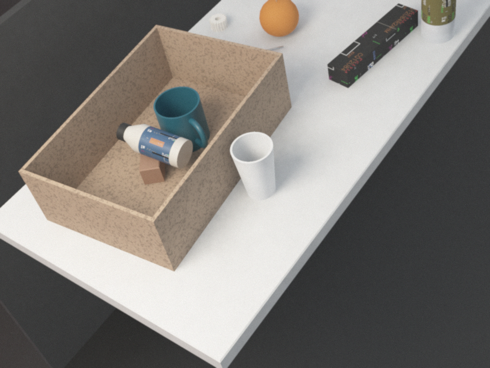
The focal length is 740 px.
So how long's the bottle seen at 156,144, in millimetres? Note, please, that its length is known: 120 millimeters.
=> According to the information above, 120 millimeters.
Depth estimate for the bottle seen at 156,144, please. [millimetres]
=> The depth is 1087 millimeters.
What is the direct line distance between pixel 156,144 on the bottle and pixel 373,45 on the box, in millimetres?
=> I get 399 millimeters.
